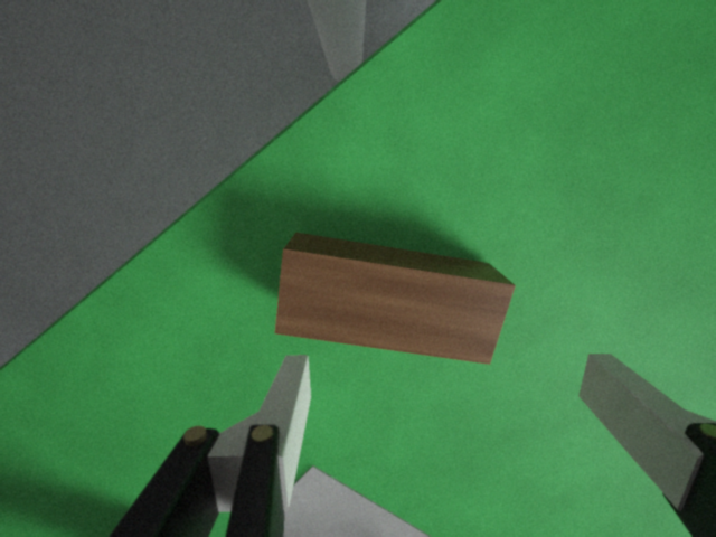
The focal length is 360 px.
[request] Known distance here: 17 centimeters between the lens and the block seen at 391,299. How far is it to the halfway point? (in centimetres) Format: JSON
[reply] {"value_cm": 8.5}
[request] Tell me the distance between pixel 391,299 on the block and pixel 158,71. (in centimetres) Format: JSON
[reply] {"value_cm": 115}
